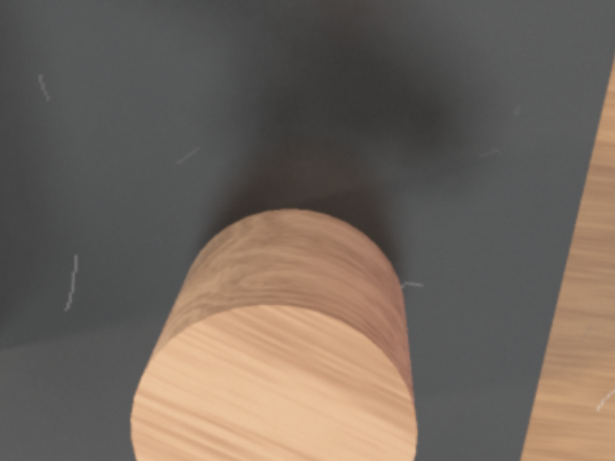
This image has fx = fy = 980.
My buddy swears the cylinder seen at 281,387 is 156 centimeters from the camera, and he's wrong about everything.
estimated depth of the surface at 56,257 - 24 centimeters
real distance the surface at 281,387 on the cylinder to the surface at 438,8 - 9 centimeters
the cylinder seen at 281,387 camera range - 19 centimeters
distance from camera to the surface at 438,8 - 22 centimeters
